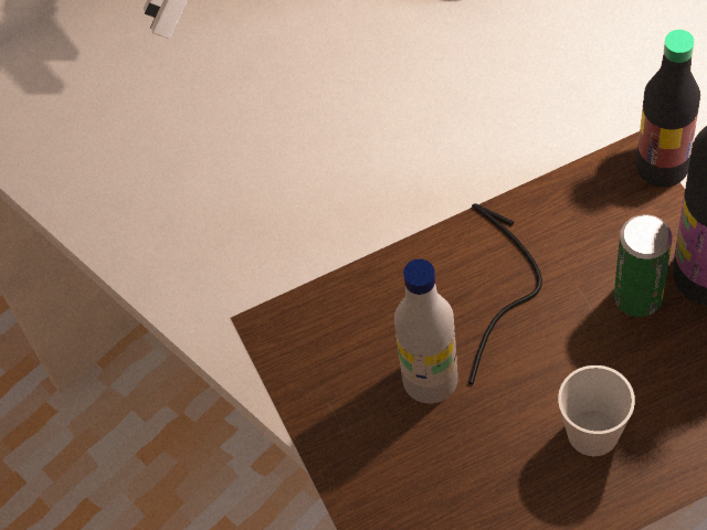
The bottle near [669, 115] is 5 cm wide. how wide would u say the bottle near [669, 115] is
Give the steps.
Physical size ≈ 5.0 cm, as given
Answer: 5.0 cm
